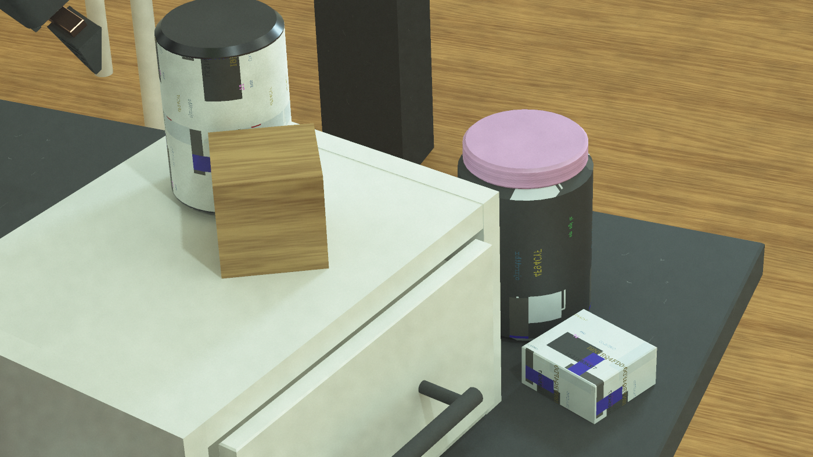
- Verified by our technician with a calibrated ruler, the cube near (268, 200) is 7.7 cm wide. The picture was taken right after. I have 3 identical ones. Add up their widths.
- Going by the figure you gave, it's 23.1 cm.
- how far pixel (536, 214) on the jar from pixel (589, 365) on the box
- A string stretched from pixel (536, 214) on the jar to pixel (589, 365) on the box would measure 13.1 cm.
